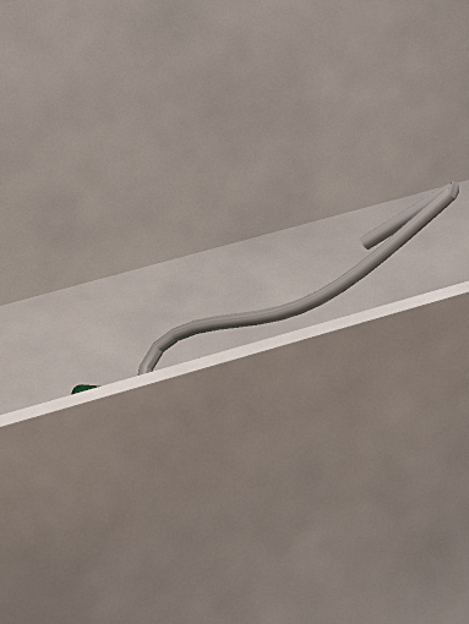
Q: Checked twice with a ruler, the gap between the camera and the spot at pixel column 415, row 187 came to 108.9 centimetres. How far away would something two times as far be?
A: 217.8 centimetres.
